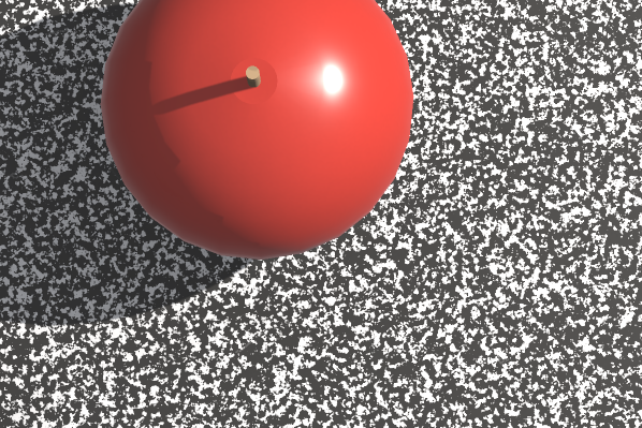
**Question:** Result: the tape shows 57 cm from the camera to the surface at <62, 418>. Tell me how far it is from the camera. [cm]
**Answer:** Depth: 57 cm.

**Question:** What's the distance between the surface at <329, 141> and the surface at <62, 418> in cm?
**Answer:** It comes to 8.2 cm.

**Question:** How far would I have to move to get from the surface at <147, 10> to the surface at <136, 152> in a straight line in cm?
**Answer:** It comes to 2.6 cm.

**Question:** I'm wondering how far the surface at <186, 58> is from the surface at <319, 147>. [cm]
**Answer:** I get 2.8 cm.

